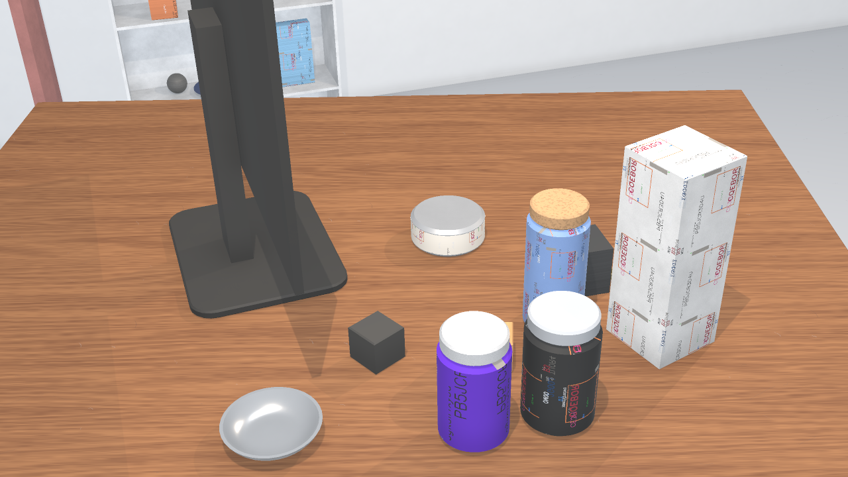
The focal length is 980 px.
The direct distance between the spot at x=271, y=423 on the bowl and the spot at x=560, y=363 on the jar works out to 26 centimetres.
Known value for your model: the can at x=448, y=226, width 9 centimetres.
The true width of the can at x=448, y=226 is 9 centimetres.
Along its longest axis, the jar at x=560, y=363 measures 14 centimetres.
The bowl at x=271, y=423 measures 10 centimetres across.
